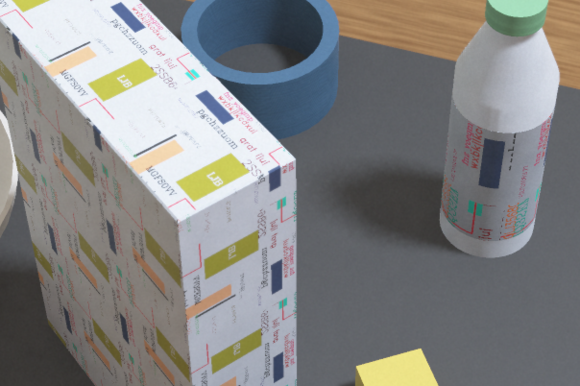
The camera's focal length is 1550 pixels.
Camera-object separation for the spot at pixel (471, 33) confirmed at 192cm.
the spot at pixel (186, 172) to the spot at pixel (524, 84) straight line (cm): 24
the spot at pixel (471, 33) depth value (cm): 192
